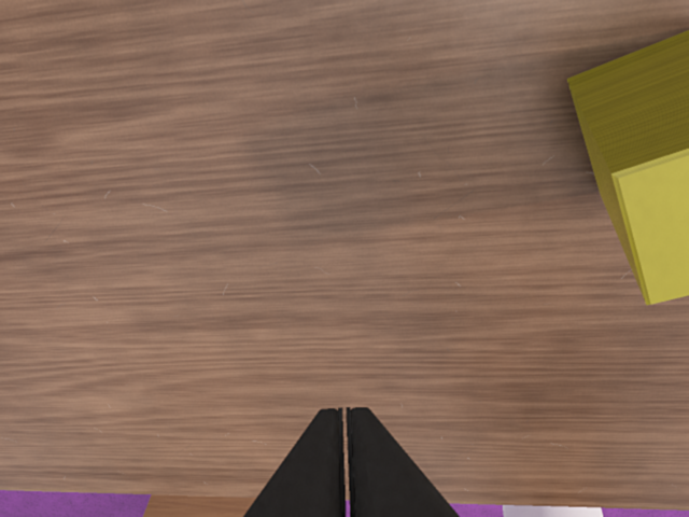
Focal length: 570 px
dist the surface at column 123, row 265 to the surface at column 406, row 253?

5.2 inches.

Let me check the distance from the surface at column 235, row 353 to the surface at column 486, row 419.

5.6 inches.

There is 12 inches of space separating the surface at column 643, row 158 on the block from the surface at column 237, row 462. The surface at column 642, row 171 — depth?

5.3 inches.

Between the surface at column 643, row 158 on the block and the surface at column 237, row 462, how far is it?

12 inches.

